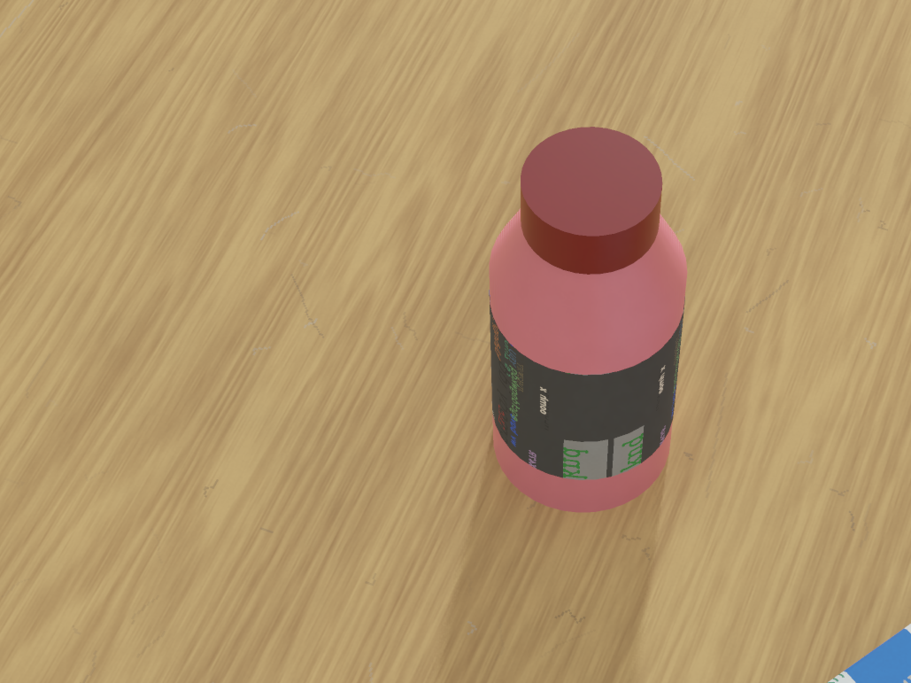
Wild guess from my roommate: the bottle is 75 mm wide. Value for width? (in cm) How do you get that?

Depth ≈ 47.5 cm
Opposite edges: (490, 319), (683, 319)
Span in pixels = 683 - 490 = 193 px
Focal length ≈ 2140 px
Actual span = depth * span in pixels / focal length = 47.5 * 193 / 2140 = 4.3 cm
